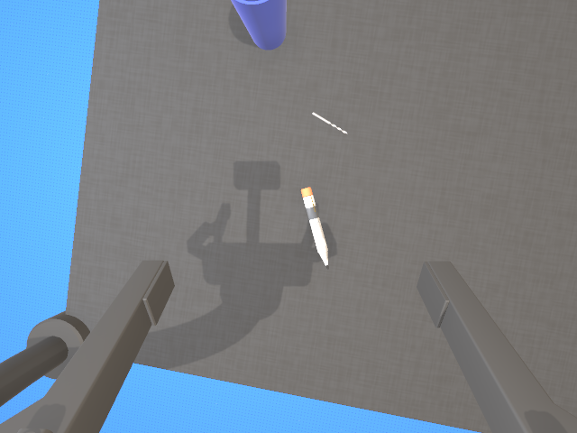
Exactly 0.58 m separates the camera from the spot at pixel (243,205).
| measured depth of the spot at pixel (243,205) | 0.58 m |
